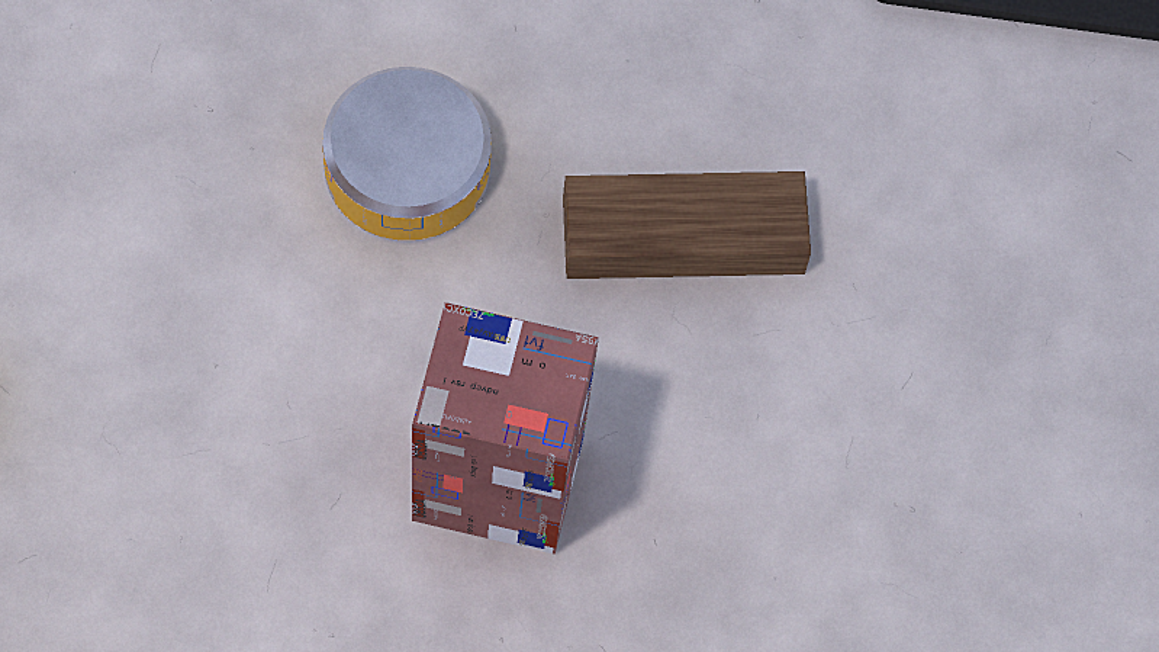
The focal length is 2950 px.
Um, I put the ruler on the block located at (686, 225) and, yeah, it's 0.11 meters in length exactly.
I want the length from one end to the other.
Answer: The answer is 0.11 meters.
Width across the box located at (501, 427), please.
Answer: 0.07 meters
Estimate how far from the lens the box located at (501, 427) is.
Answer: The depth is 1.2 meters.
